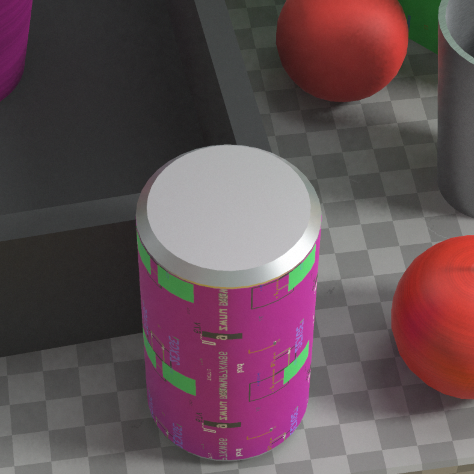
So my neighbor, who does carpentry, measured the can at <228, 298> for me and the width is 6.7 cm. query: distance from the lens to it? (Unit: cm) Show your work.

True size ~ 6.7 cm (given)
Edge pixels: (141, 298), (314, 307)
Apparent size = sqrt((314 - 141)**2 + (307 - 298)**2) = 173 px
Focal length ~ 1640 px
Depth = focal length * true size / apparent size = 1640 * 6.7 / 173 = 63.5 cm
